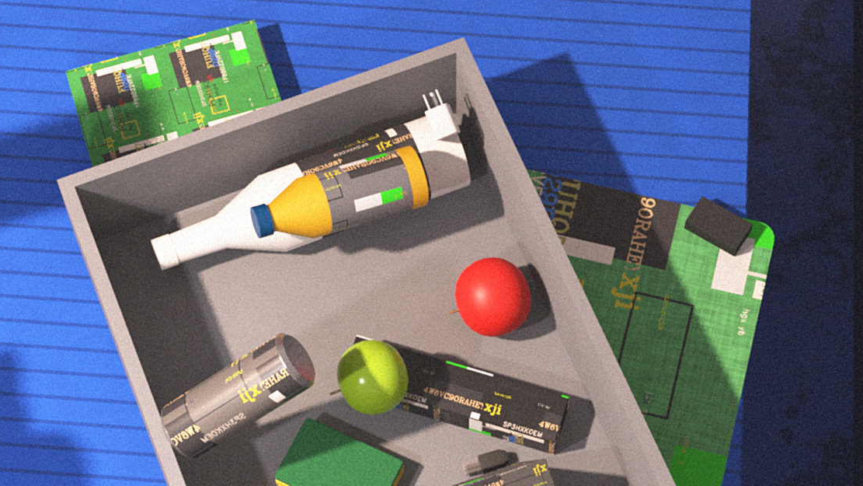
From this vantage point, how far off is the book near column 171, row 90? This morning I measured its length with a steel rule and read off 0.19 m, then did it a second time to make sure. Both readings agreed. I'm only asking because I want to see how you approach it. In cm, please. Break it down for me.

Physical span = 19.0 cm (given)
Edge pixels: (79, 118), (269, 64)
Span in pixels = √((269 − 79)² + (118 − 64)²) = 198 px
Focal length ≈ 2360 px
Distance = focal length × physical span / span in pixels = 2360 × 19.0 / 198 = 226.5 cm
